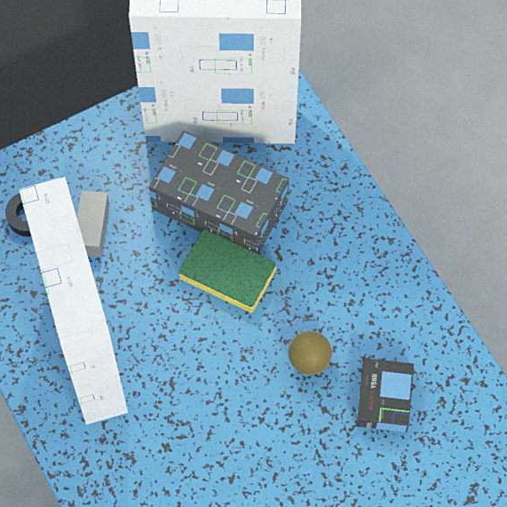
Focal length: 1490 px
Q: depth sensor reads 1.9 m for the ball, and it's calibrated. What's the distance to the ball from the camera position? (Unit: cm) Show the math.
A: Depth = 190.0 cm (from the question)
So the depth is 190.0 cm.
